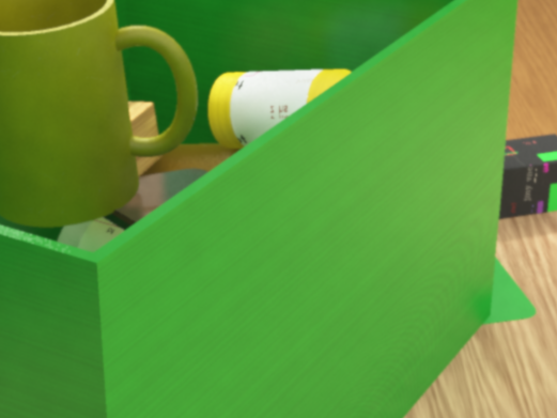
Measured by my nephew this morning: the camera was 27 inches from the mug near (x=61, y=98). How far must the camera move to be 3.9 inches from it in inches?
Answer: 23.1
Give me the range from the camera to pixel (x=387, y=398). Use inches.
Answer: 28.8
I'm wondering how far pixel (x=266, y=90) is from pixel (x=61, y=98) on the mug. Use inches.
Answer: 5.3
